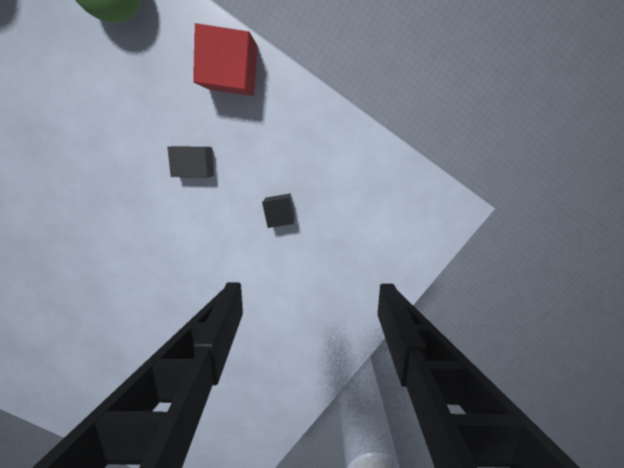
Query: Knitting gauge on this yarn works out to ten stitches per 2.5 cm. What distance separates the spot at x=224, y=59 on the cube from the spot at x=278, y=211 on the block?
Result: Approximately 16.9 cm.
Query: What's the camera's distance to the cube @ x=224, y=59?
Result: 32.1 cm from the camera.
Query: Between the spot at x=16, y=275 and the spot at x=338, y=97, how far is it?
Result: roughly 50.2 cm
